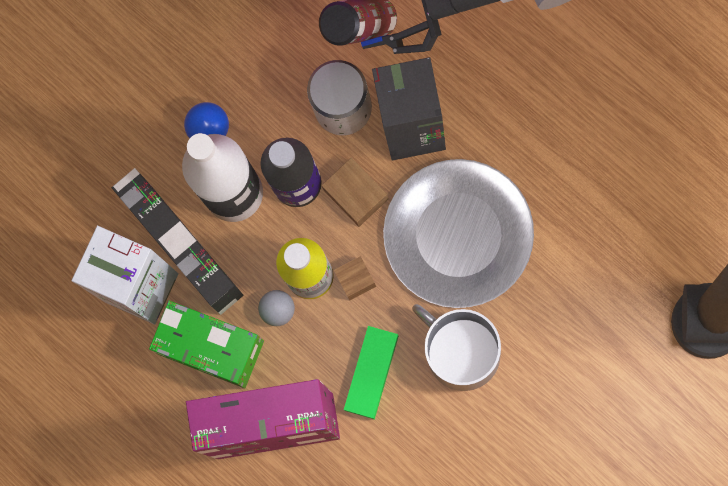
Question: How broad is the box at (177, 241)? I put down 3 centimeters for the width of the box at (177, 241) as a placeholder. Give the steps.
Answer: Depth ≈ 247.9 cm
Endpoints: (165, 251), (189, 231)
Apparent span = √((189 − 165)² + (251 − 231)²) = 31 px
Focal length ≈ 2020 px
True span = depth × apparent span / focal length = 247.9 × 31 / 2020 = 3.8 cm
